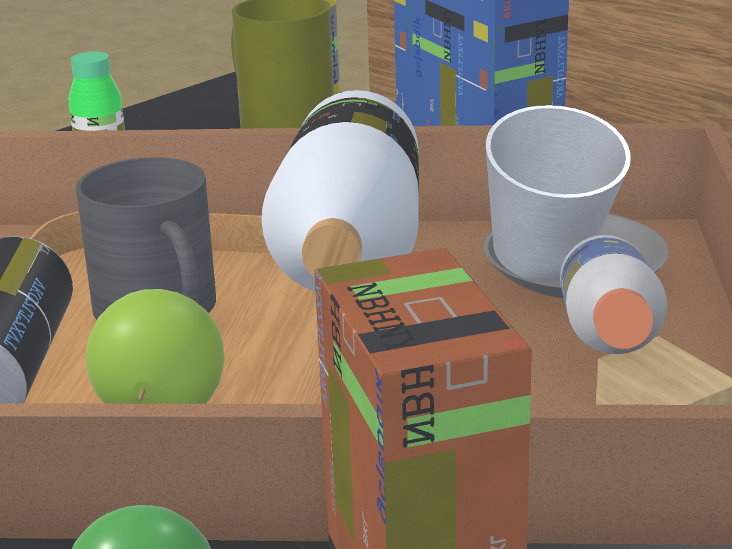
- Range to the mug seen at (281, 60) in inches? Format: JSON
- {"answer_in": 46}
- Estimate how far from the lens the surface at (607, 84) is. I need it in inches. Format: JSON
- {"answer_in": 52.7}
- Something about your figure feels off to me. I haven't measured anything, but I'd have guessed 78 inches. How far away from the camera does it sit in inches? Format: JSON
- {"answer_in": 52.7}
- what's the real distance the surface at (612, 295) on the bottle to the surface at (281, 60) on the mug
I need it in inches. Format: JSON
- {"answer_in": 20.4}
